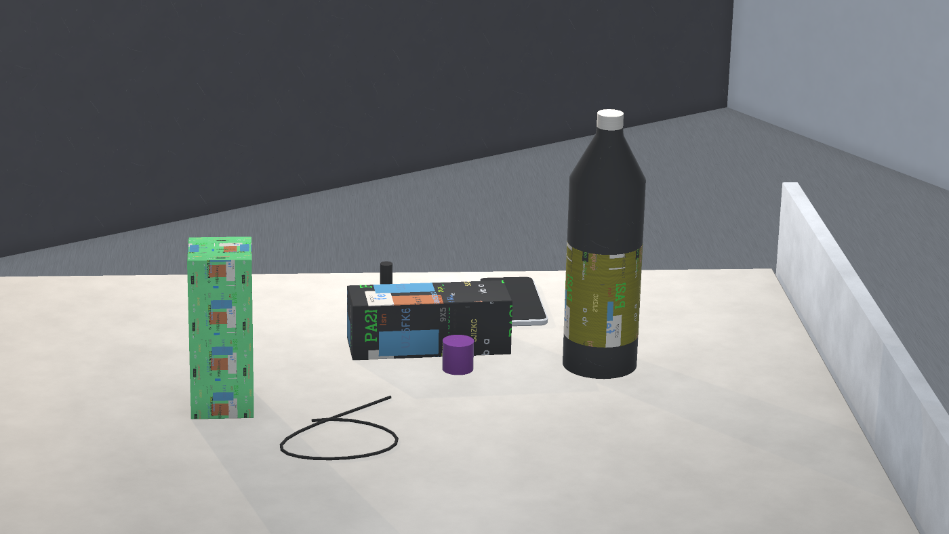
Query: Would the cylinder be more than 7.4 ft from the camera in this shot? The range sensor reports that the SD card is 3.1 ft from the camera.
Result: Yes.
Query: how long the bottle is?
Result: Approx. 1 ft.
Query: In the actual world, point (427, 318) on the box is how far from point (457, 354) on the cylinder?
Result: Approx. 0.2 ft.
